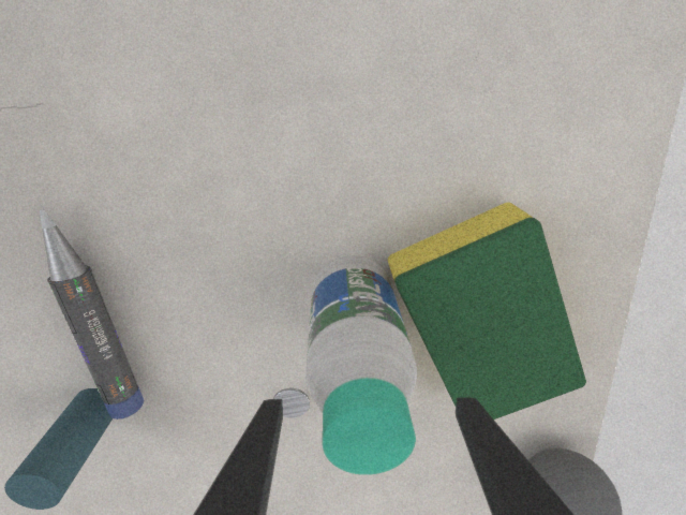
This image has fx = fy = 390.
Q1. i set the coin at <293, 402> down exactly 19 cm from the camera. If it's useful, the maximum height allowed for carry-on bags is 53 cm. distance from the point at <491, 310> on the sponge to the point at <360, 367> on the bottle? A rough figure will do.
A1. I get 7 cm.

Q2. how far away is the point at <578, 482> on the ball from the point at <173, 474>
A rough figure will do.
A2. I get 20 cm.

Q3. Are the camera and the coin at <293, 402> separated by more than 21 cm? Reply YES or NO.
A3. NO

